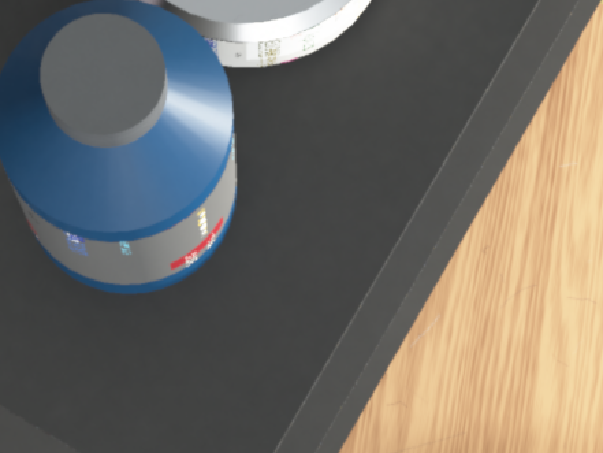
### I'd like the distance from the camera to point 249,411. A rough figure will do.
The camera is 27 inches from point 249,411.

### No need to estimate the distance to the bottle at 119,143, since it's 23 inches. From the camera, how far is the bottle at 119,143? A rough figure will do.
Depth: 23 inches.

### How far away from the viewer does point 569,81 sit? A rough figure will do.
Depth: 49 inches.

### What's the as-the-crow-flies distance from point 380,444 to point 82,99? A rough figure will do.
I get 26 inches.

